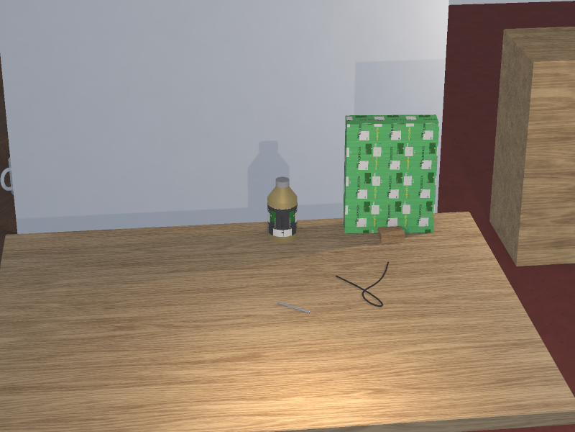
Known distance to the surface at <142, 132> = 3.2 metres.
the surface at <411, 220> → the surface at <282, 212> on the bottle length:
0.3 metres
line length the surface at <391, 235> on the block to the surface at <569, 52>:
1.7 metres
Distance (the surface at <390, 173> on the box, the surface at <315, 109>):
0.4 metres
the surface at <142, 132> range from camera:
3.2 metres
